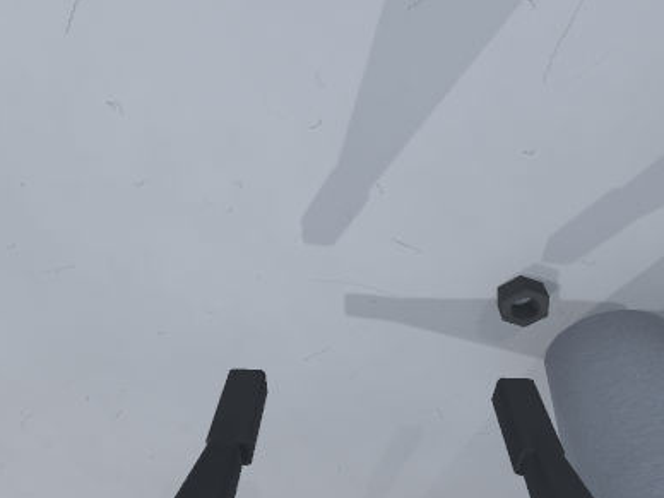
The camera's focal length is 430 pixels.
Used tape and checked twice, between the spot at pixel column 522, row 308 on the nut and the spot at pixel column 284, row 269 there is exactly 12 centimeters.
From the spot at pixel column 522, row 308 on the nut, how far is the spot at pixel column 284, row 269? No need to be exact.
12 centimeters

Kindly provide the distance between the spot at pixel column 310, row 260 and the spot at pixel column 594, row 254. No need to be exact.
approx. 13 centimeters

